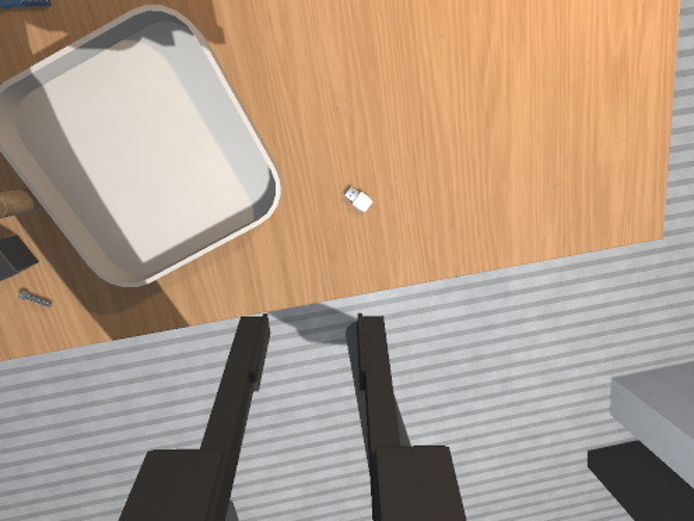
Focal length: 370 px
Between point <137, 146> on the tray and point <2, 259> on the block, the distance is 17.1 centimeters.
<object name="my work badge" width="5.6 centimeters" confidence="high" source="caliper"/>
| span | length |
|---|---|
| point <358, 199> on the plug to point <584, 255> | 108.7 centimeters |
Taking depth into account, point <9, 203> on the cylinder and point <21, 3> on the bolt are 18.1 centimeters apart.
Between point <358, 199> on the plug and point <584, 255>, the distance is 108.7 centimeters.
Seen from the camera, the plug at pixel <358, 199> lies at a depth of 40.9 centimeters.
